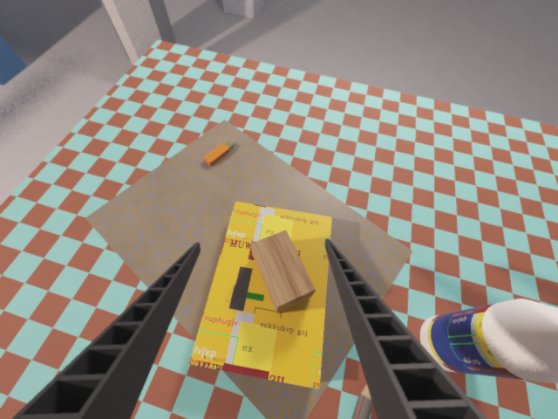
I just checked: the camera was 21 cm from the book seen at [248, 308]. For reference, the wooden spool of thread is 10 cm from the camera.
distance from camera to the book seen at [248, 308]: 21 cm
